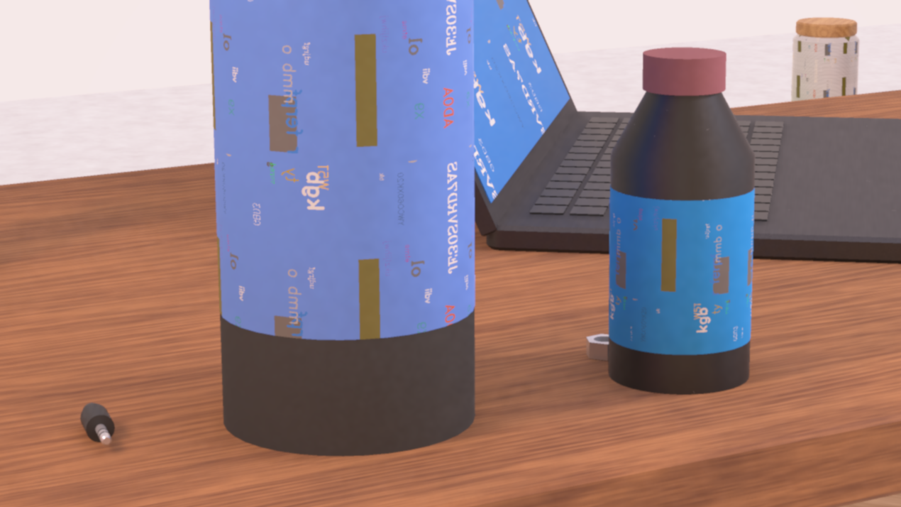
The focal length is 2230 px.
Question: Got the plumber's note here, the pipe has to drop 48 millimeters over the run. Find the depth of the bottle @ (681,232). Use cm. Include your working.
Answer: Physical span: about 5.2 cm
Edge pixels: (609, 219), (752, 222)
Apparent span = sqrt((752 - 609)^2 + (222 - 219)^2) = 143 px
Distance from the camera = focal length * physical span / apparent span = 2230 * 5.2 / 143 = 81.1 cm
